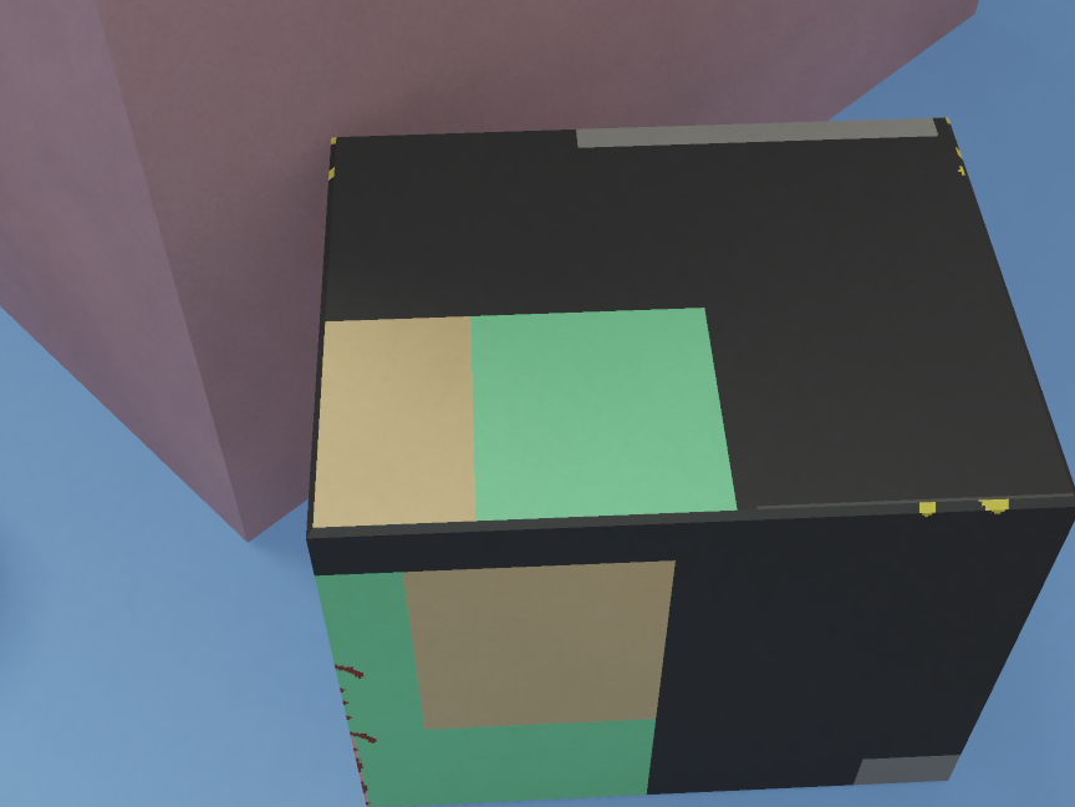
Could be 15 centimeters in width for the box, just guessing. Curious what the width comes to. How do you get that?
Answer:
Depth ≈ 15.9 cm
Endpoints: (310, 474), (1057, 439)
Span in the image = sqrt((1057 - 310)^2 + (474 - 439)^2) = 748 px
Focal length ≈ 1460 px
Real span = depth * span in the image / focal length = 15.9 * 748 / 1460 = 8.1 cm
